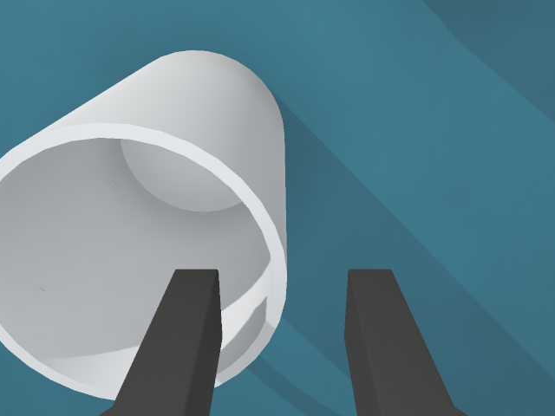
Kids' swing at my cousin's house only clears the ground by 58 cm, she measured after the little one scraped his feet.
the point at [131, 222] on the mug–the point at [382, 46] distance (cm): 12
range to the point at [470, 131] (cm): 21
